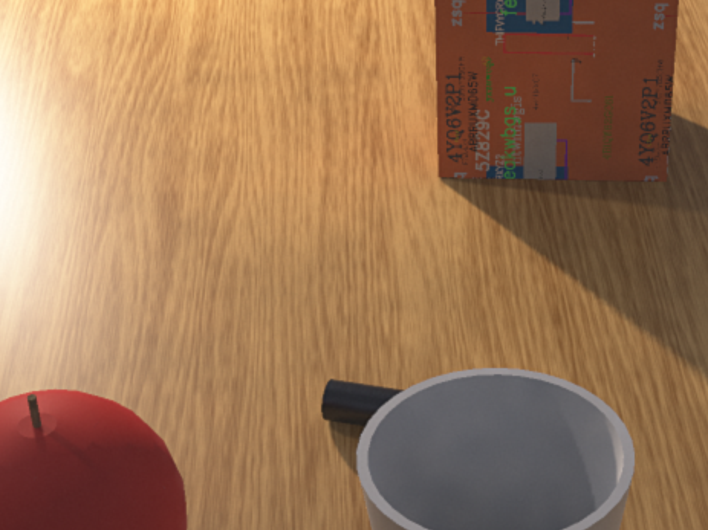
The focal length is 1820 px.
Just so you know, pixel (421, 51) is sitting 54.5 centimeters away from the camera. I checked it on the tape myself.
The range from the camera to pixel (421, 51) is 54.5 centimeters.
